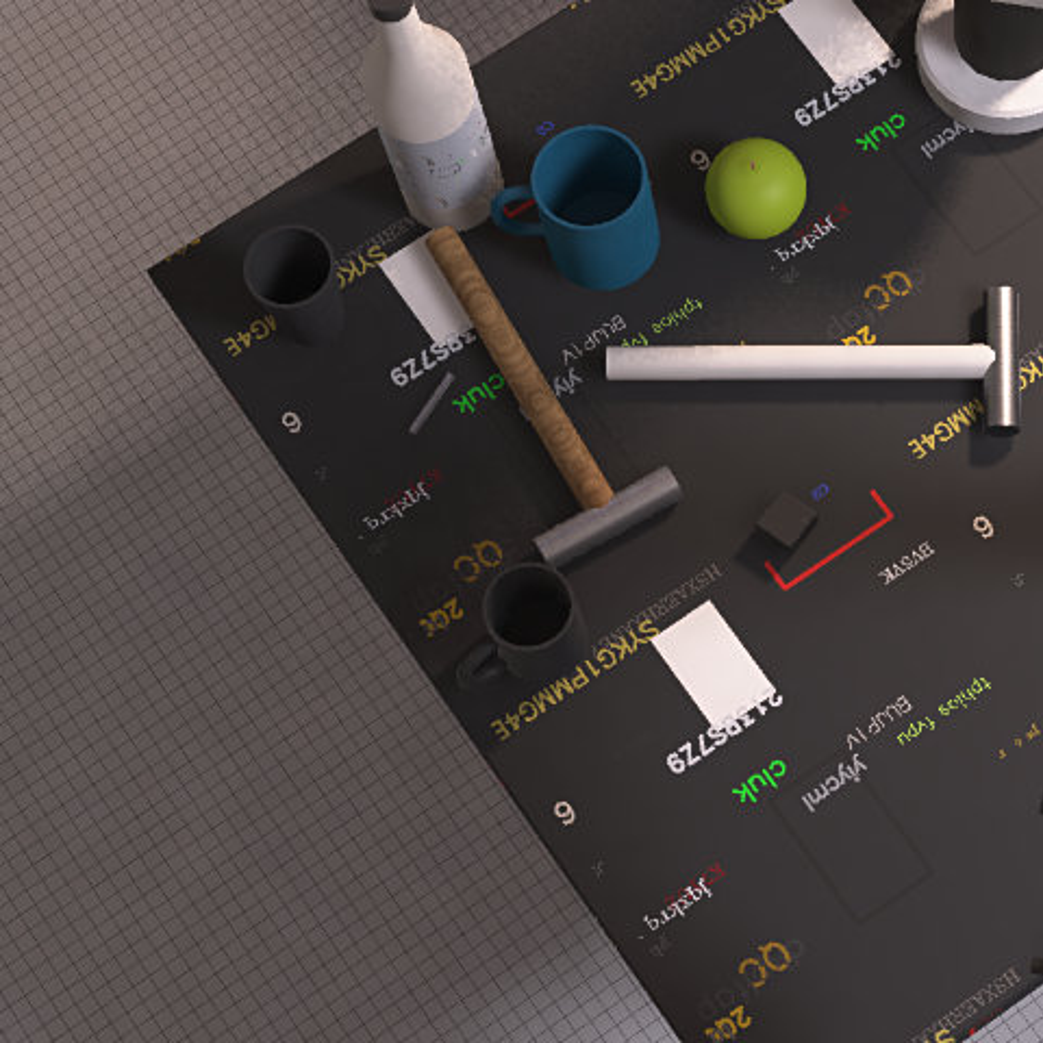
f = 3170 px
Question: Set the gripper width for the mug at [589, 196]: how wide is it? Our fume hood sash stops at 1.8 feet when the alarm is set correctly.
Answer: Approximately 0.4 feet.

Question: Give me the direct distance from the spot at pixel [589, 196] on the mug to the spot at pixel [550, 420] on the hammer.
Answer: Somewhere around 0.6 feet.

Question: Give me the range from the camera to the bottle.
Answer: Around 7.3 feet.

